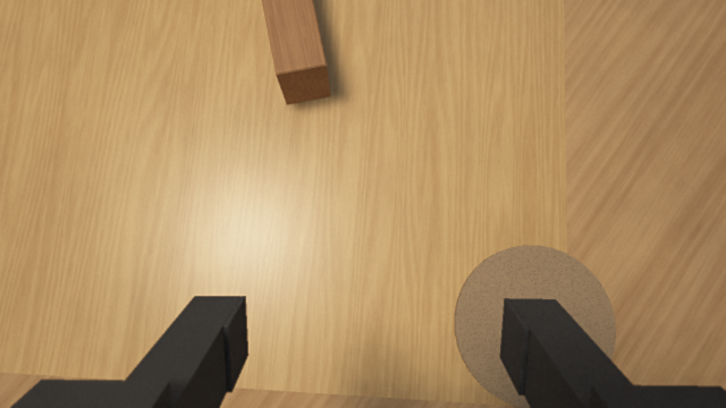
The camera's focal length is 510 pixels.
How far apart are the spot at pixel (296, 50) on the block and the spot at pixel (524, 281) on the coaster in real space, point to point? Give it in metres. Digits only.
0.183

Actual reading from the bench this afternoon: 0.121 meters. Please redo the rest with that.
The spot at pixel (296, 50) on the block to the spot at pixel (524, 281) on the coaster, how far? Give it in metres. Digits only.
0.121

